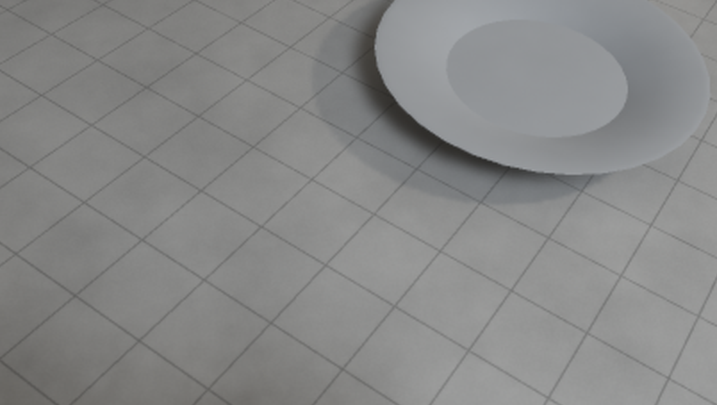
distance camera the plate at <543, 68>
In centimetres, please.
33.9 cm.
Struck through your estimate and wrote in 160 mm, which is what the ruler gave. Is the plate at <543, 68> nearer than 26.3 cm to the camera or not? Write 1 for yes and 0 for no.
1
